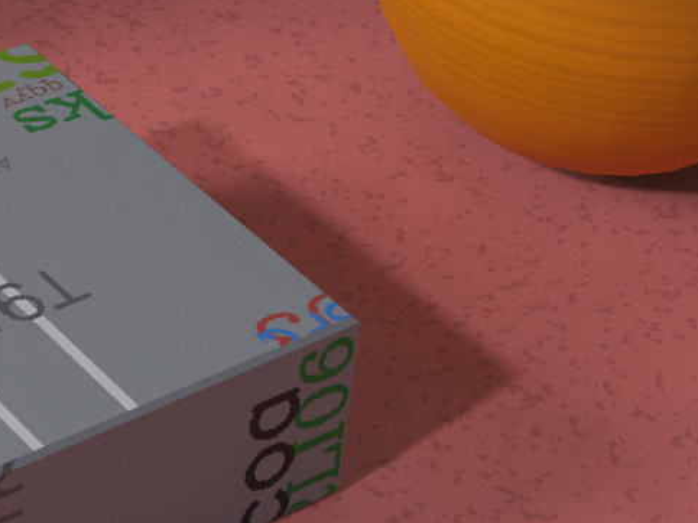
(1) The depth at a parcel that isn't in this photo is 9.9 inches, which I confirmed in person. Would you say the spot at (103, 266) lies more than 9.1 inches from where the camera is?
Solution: yes
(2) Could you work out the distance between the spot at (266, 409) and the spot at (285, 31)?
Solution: 5 inches
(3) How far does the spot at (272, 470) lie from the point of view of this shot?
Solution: 12.6 inches
